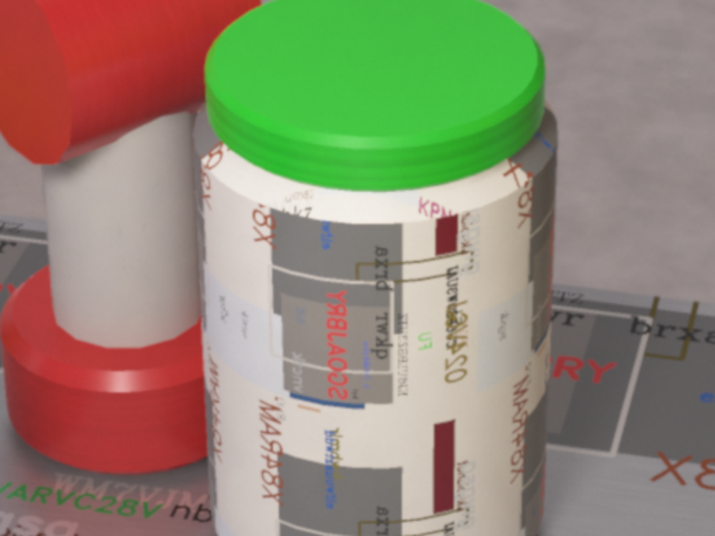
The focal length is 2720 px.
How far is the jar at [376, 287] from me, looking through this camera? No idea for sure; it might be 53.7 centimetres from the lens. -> Estimated at 64.1 centimetres.
